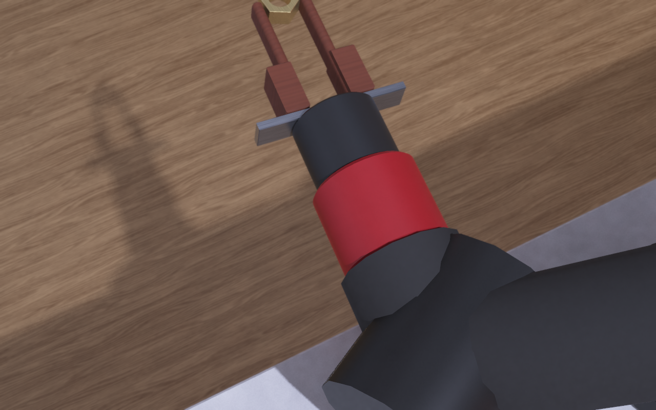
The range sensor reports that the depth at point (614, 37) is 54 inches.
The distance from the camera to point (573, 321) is 13.3 inches.
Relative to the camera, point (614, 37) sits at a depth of 54 inches.
